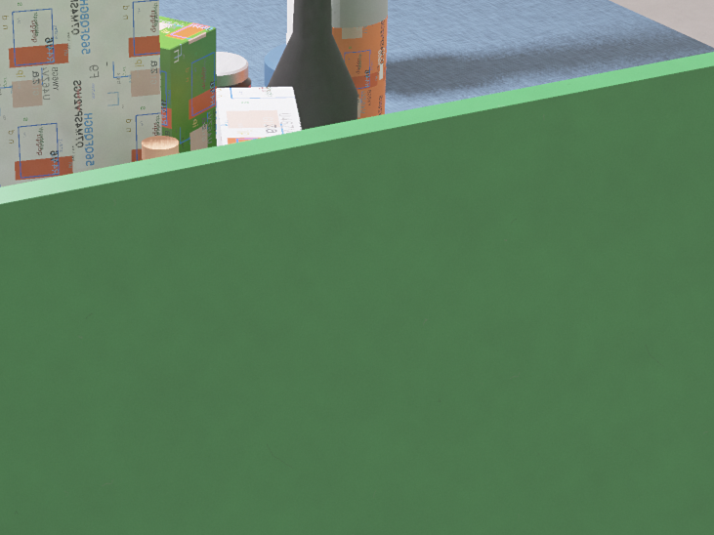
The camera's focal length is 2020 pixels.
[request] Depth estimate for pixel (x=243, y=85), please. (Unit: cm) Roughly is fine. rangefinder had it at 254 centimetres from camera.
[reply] It's 254 centimetres, as stated.
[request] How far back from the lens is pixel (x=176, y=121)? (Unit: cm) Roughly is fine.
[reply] 231 centimetres from the camera.
